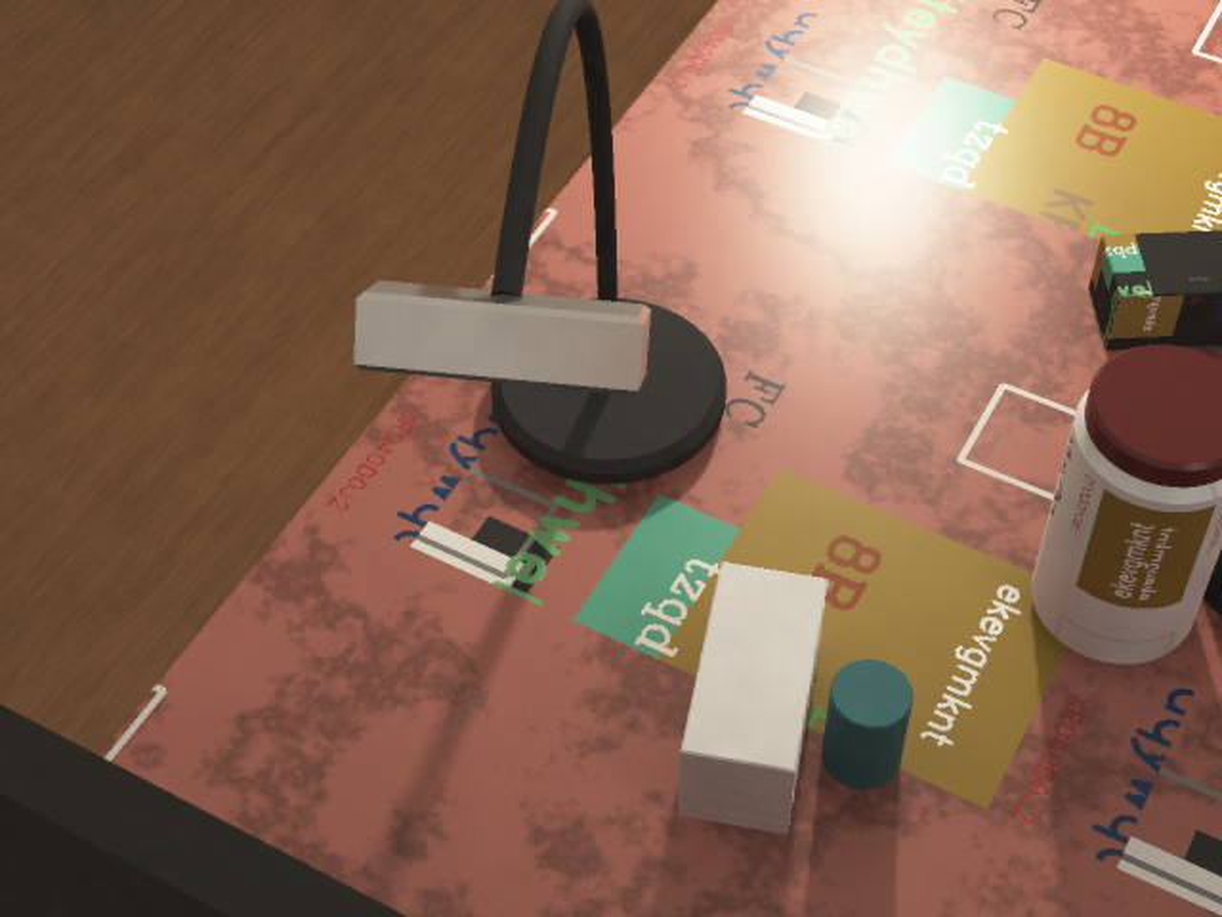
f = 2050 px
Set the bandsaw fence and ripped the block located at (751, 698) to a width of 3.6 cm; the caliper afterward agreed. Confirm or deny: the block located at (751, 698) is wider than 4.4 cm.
No.

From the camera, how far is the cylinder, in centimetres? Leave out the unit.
64.2

